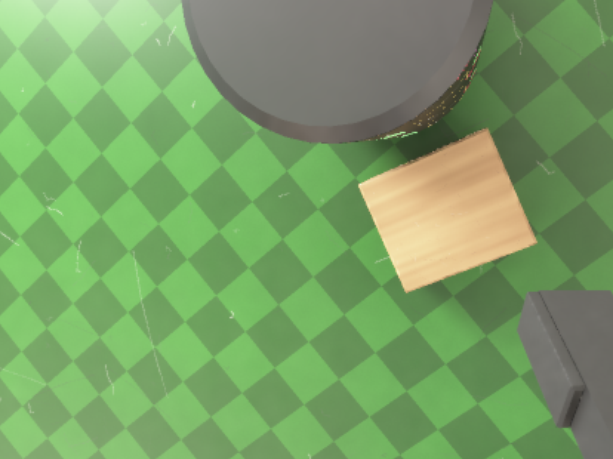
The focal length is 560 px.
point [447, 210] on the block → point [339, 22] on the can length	104mm
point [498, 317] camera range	232mm
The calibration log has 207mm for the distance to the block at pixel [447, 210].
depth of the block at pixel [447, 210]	207mm
